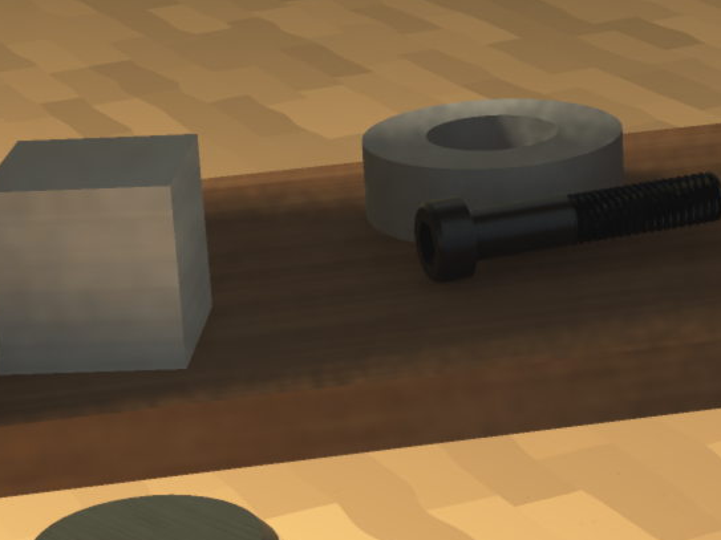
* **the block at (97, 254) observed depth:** 545mm
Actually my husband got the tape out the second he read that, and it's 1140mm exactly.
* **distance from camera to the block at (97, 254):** 1140mm
